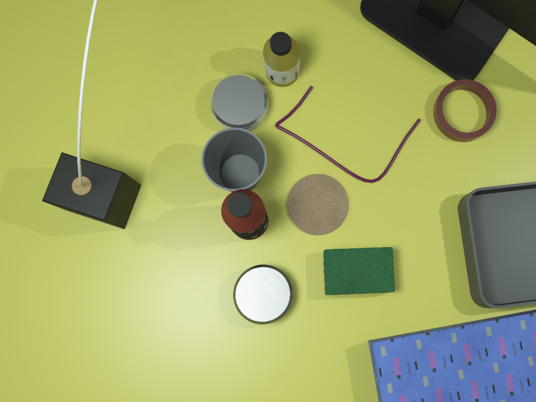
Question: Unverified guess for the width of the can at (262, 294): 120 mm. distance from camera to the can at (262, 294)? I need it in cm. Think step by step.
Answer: Physical span ≈ 8.4 cm
Endpoints: (233, 294), (292, 294)
Span in the image = 292 − 233 = 59 px
Focal length ≈ 650 px
Distance = focal length × physical span / span in the image = 650 × 8.4 / 59 = 92.5 cm
